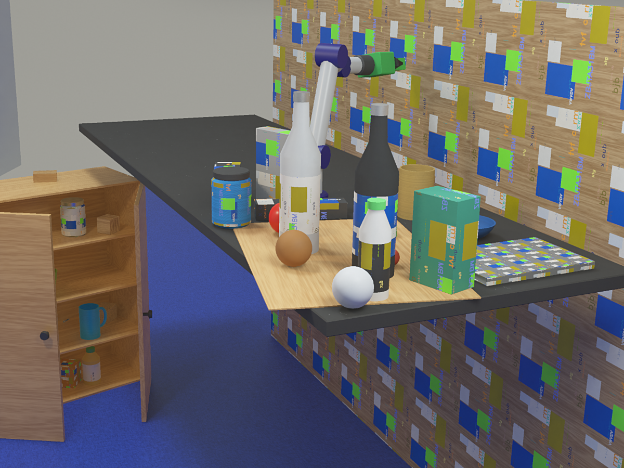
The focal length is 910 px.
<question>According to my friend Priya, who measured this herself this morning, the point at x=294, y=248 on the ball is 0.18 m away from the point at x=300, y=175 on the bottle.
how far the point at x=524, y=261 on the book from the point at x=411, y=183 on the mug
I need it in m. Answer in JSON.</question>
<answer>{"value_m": 0.46}</answer>
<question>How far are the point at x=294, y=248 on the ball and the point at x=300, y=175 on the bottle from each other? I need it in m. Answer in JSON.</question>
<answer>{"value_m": 0.18}</answer>
